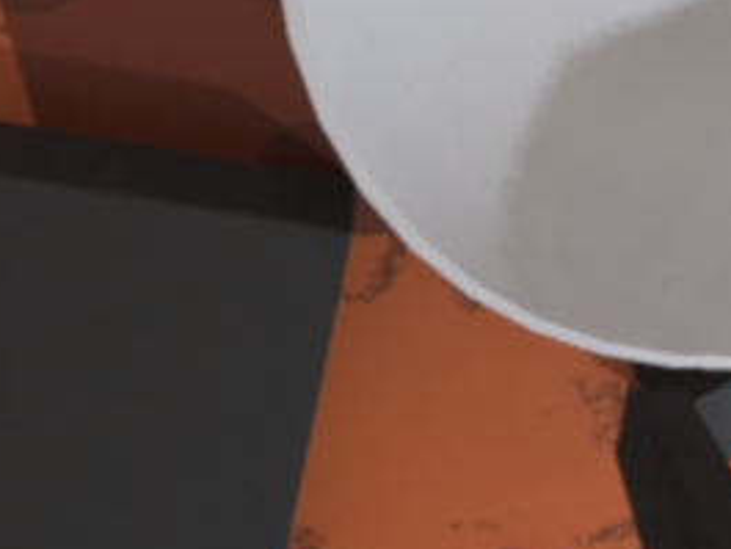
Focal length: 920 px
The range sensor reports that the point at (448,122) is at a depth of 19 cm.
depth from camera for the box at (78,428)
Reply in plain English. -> That's 24 cm.
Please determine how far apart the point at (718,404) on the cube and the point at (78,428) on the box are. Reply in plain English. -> I get 16 cm.
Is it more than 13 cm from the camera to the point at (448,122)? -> Yes.
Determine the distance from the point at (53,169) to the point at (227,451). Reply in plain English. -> Straight line: 9 cm.
